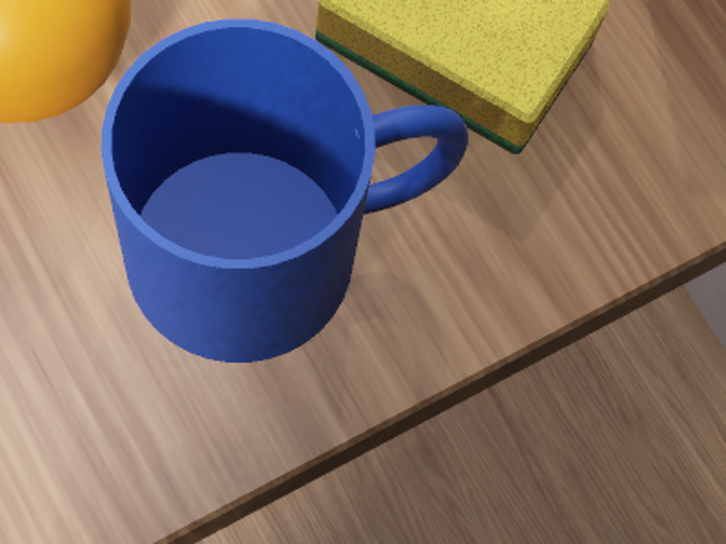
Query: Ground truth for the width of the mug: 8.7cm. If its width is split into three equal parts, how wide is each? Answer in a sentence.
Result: It works out to 2.9cm.
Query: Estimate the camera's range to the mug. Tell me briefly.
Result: Depth: 48.4cm.
